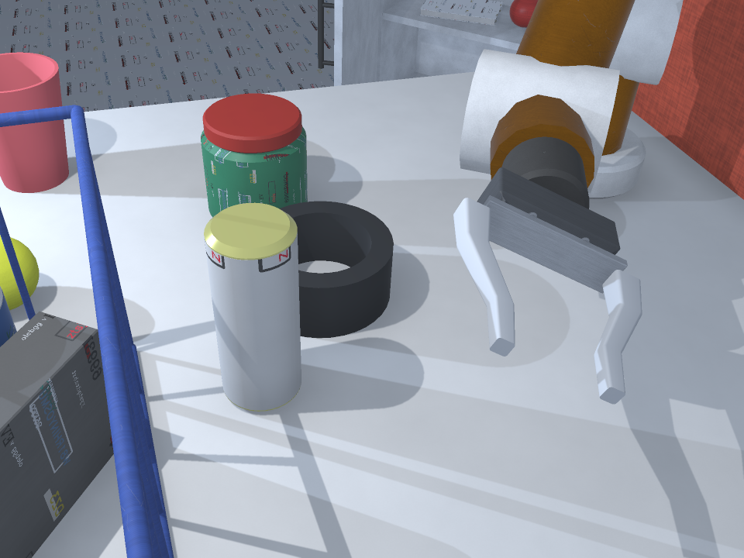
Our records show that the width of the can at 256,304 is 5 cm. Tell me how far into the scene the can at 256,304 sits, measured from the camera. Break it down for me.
Physical size = 5.0 cm (given)
Edges: (213, 308), (298, 305)
Apparent size = √((298 − 213)² + (308 − 305)²) = 85 px
Focal length ≈ 750 px
Distance = focal length × physical size ÷ apparent size = 750 × 5.0 ÷ 85 = 44.1 cm
